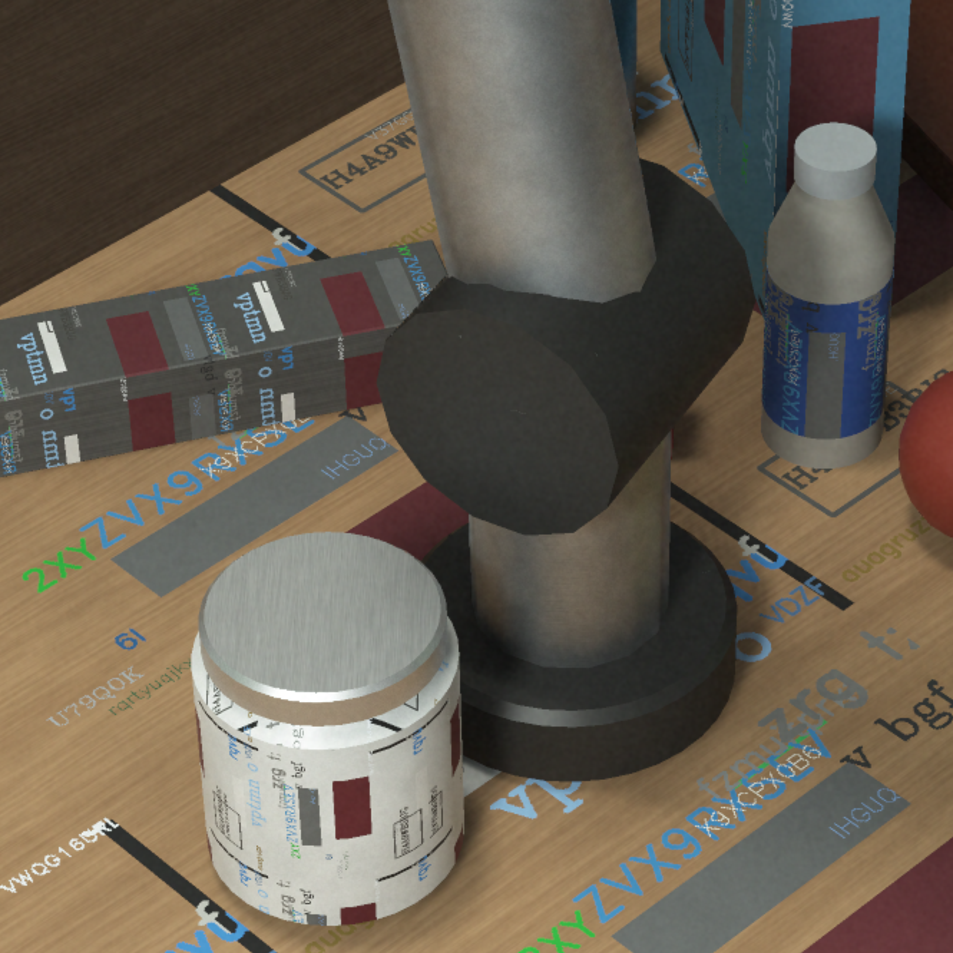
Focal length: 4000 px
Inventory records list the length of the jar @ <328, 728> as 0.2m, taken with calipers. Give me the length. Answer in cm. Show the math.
True size = 20.0 cm (your figure)
Answer: 20.0 cm
